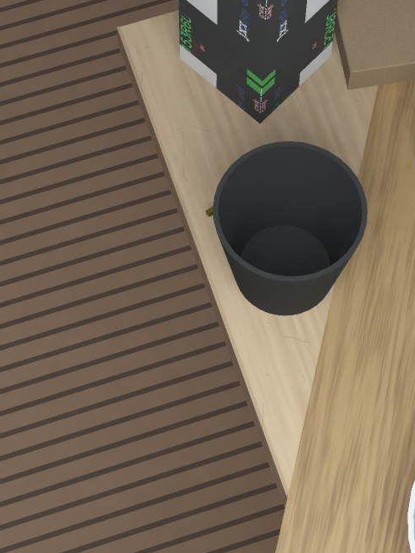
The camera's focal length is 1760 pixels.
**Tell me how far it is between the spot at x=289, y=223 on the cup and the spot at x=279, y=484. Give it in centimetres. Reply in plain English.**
A straight line from the spot at x=289, y=223 on the cup to the spot at x=279, y=484 would be 16 centimeters long.

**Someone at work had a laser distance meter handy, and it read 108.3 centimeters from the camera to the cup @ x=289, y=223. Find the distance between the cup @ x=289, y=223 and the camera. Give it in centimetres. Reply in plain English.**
Relative to the camera, the cup @ x=289, y=223 sits at a depth of 108.3 centimeters.

